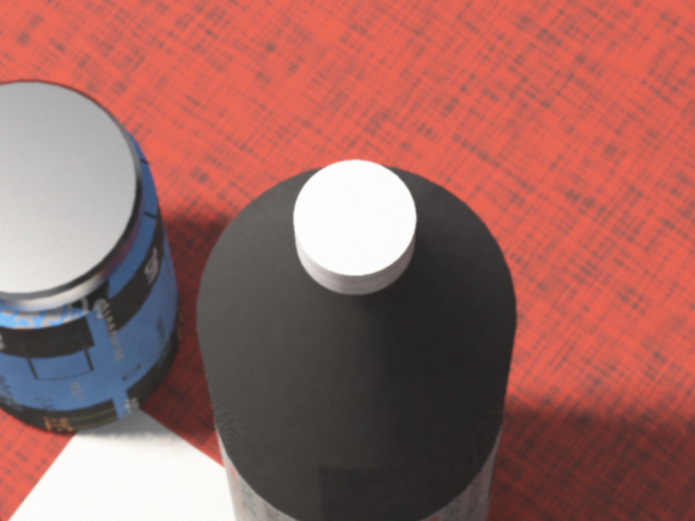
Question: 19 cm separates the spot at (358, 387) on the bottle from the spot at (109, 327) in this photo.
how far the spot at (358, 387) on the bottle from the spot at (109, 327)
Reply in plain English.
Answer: The direct distance between the spot at (358, 387) on the bottle and the spot at (109, 327) works out to 19 cm.

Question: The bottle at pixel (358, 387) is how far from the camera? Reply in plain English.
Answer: The distance from the camera to the bottle at pixel (358, 387) is 75.1 cm.

